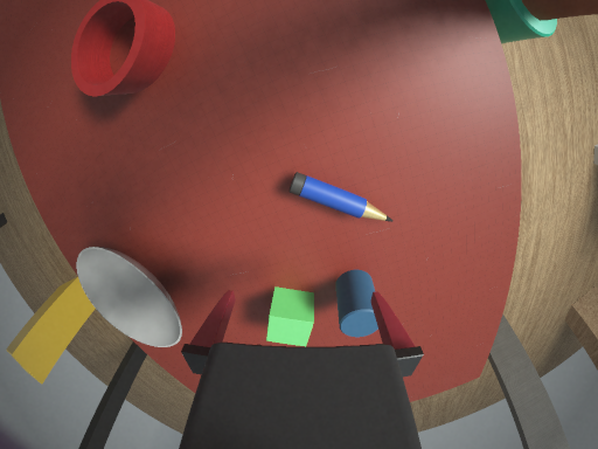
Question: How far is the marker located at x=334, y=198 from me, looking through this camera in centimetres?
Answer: 20.2 cm

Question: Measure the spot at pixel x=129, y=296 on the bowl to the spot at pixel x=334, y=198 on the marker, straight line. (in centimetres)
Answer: 33.9 cm

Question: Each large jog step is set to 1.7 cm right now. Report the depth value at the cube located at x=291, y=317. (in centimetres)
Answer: 23.8 cm

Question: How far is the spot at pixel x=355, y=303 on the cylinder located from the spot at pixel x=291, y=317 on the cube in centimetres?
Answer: 6.8 cm

